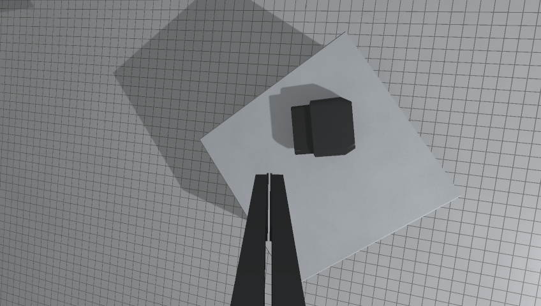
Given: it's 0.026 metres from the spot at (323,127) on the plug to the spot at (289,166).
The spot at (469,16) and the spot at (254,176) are 0.149 metres apart.
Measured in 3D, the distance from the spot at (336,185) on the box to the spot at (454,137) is 0.087 metres.
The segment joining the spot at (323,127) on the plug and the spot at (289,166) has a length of 0.026 metres.
